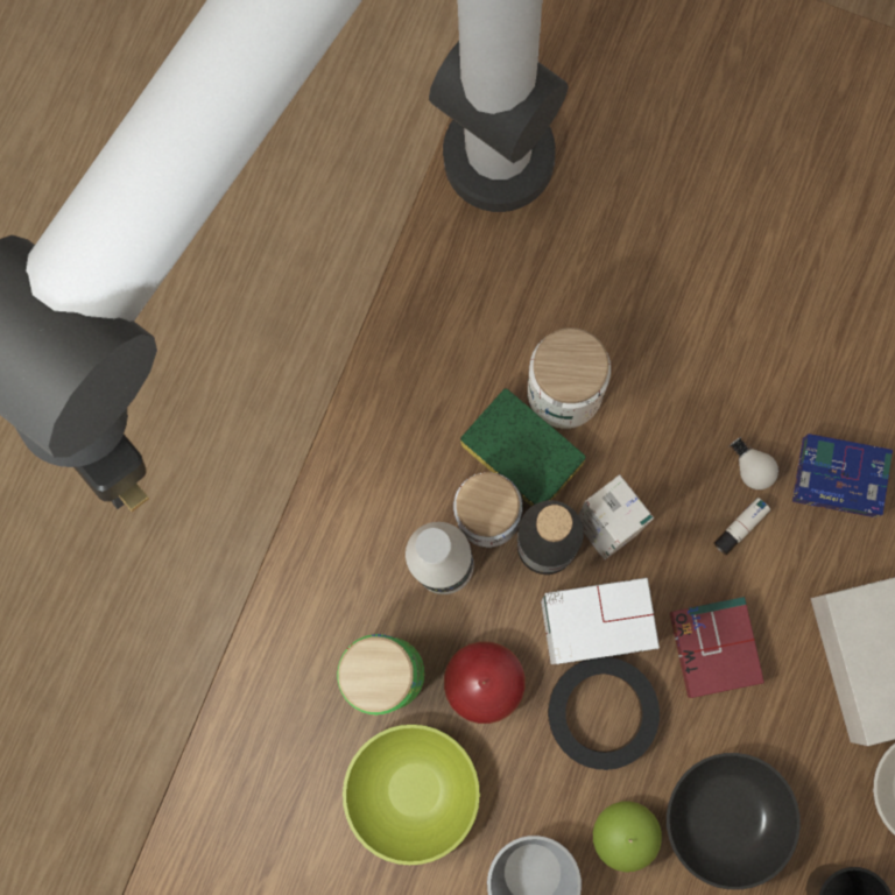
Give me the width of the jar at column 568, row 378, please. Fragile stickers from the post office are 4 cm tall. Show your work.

Depth ≈ 131.8 cm
Edge pixels: (531, 365), (605, 390)
Size in pixels = √((605 − 531)² + (390 − 365)²) = 78 px
Focal length ≈ 1400 px
Actual size = depth × size in pixels / focal length = 131.8 × 78 / 1400 = 7.3 cm
